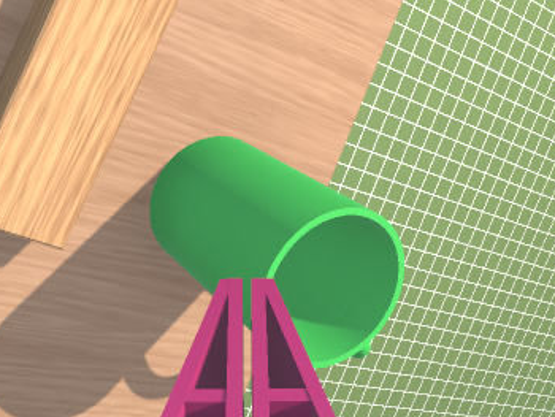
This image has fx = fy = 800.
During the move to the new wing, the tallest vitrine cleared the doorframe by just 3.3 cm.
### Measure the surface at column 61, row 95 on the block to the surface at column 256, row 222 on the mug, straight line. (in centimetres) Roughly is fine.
Around 9 cm, point to point.

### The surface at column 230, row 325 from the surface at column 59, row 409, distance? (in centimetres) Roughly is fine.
About 33 cm.

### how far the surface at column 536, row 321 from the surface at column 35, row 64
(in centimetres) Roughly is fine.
It's about 204 cm.

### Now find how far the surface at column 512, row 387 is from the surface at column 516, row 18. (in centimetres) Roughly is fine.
I'd say 101 cm.

